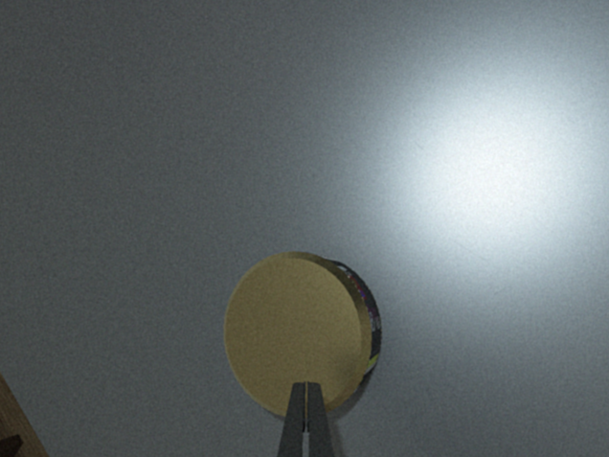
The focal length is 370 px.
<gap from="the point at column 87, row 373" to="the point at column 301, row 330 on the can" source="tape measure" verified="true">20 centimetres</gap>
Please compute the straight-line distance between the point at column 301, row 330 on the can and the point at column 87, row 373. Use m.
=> 0.2 m
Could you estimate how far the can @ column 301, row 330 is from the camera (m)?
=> 0.183 m
